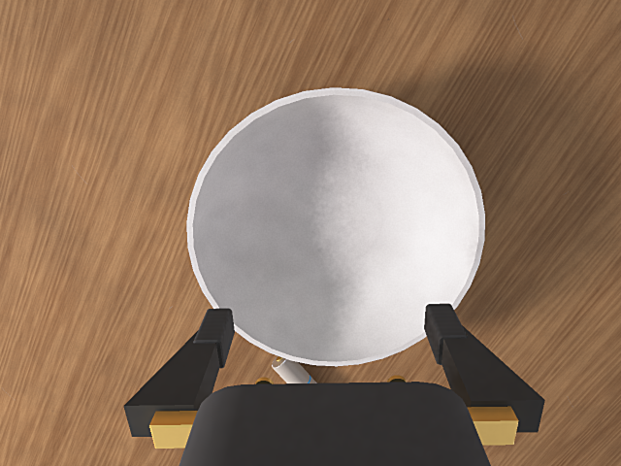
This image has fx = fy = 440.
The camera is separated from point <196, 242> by 22.1 centimeters.
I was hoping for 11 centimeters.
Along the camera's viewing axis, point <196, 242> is 22.1 centimeters out.
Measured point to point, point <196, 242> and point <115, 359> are 13 centimeters apart.
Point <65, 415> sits 30.9 centimeters from the camera.
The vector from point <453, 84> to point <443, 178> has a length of 5 centimeters.
